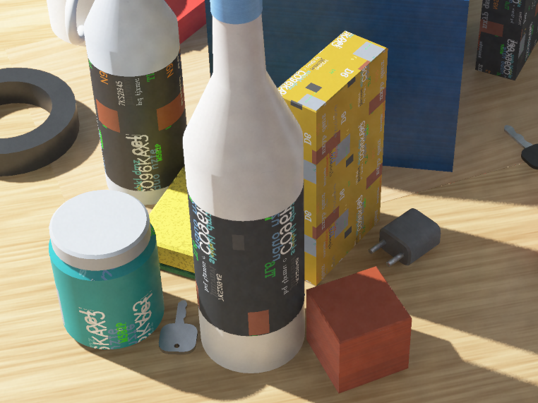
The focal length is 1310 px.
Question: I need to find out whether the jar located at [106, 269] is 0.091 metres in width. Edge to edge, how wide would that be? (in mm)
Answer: Roughly 72 millimetres.

